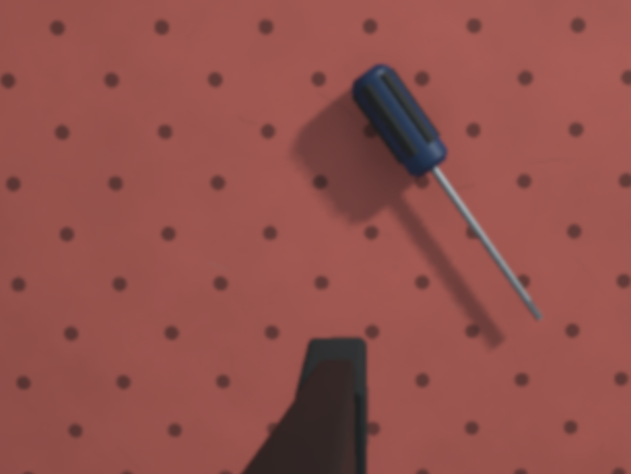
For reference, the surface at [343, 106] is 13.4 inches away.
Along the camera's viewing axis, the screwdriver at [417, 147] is 12.6 inches out.
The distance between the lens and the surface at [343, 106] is 13.4 inches.
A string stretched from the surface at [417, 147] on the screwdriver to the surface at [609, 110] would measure 3.6 inches.
